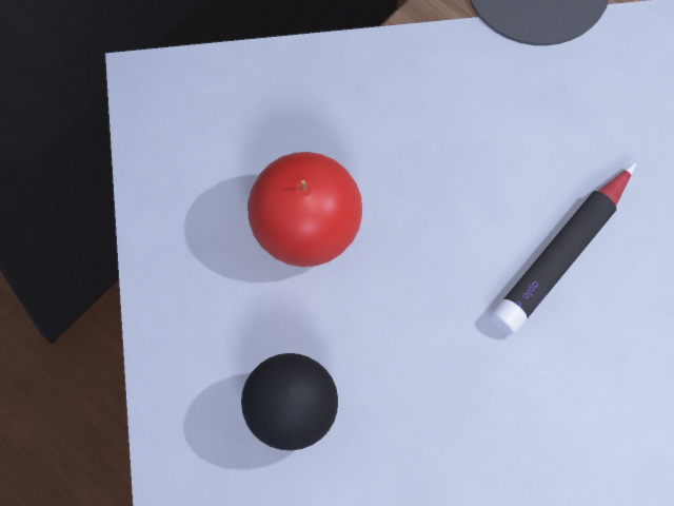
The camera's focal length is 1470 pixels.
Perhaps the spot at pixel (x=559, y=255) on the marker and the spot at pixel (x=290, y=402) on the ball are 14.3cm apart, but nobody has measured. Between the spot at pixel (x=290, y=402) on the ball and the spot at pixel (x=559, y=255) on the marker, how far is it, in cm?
19.6
